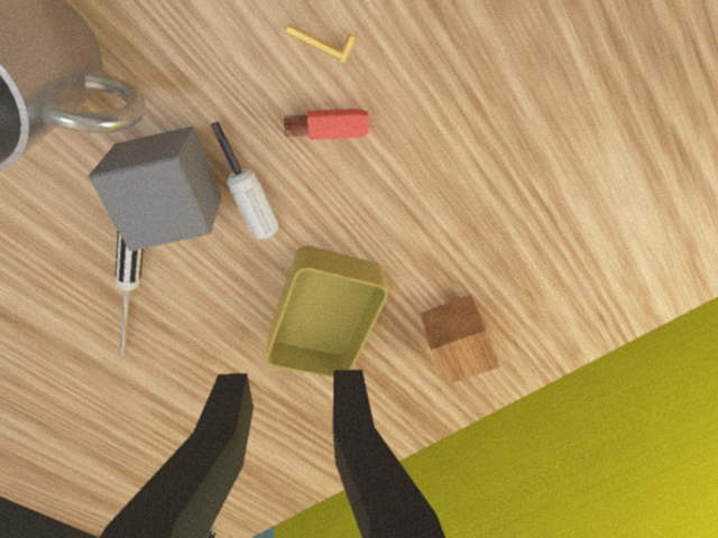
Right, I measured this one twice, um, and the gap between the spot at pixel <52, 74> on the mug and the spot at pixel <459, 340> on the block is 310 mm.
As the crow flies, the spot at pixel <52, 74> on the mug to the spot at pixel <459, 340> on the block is 310 mm.
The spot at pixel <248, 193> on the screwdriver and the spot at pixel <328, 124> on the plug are 69 mm apart.
